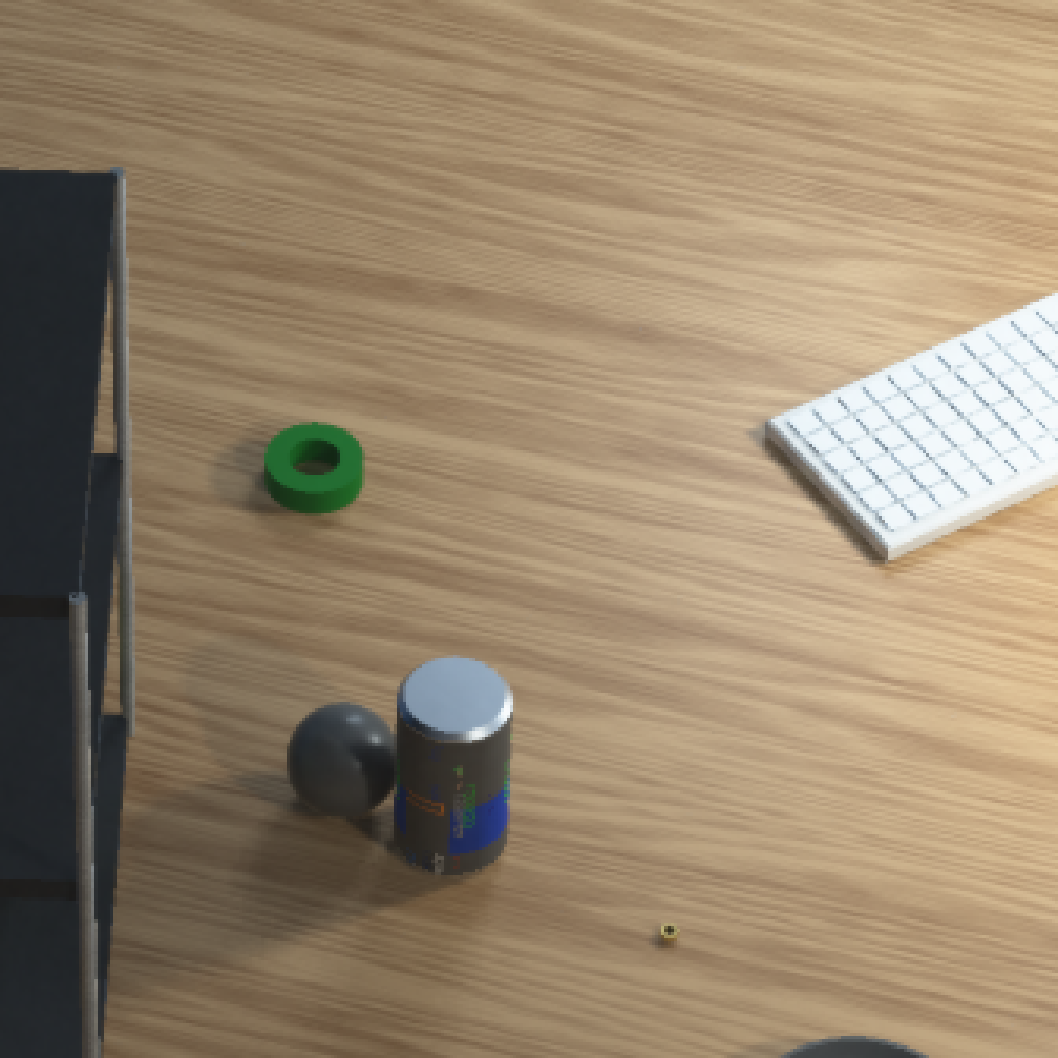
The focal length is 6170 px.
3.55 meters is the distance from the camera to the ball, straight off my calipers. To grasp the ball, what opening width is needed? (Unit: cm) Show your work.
Depth = 355.0 cm (given)
Edge pixels: (288, 760), (392, 760)
Span in the image = 392 - 288 = 104 px
Physical span = depth * span in the image / focal length = 355.0 * 104 / 6170 = 6.0 cm
